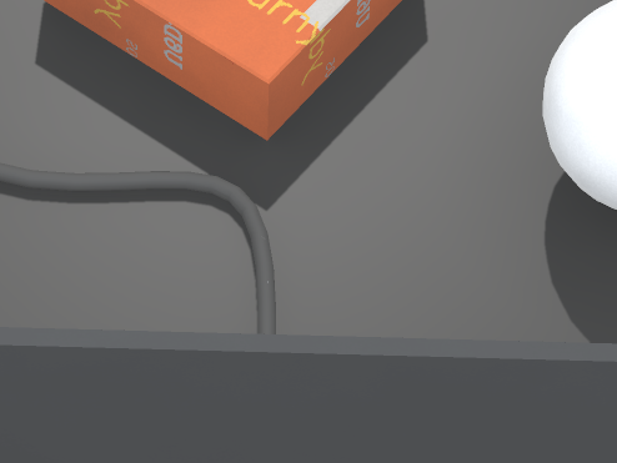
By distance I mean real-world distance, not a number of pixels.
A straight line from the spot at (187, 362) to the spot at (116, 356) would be 18 millimeters long.
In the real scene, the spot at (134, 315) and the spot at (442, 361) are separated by 170 millimeters, point to point.
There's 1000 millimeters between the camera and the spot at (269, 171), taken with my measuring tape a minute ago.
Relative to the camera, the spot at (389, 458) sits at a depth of 867 millimeters.
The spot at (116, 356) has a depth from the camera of 830 millimeters.
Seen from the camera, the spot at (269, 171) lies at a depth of 1000 millimeters.
